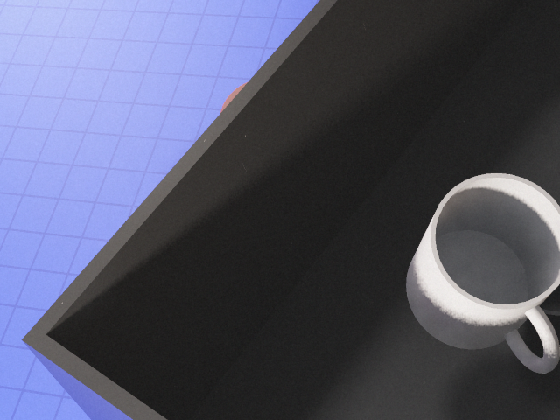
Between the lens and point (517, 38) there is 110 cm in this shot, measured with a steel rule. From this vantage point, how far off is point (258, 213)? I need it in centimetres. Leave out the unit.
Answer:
92.2
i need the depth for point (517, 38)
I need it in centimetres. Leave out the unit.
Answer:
110
